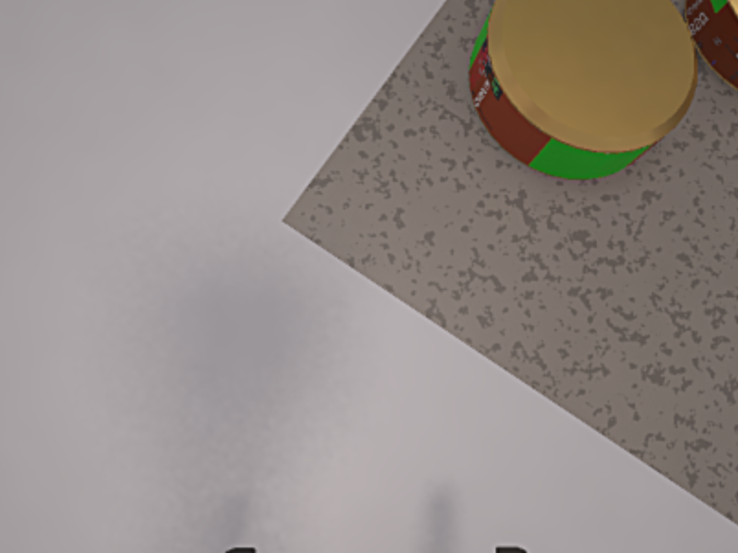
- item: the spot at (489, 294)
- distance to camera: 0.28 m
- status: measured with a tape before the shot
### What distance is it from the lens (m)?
0.28 m

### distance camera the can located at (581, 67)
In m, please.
0.271 m

